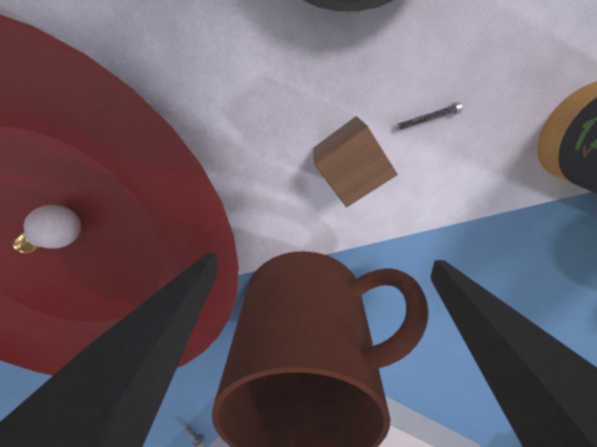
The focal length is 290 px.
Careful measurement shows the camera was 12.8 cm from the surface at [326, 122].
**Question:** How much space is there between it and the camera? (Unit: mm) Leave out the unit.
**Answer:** 128

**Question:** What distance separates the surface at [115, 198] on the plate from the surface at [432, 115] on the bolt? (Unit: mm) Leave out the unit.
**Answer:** 155

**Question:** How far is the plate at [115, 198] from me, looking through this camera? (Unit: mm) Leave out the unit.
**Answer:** 145

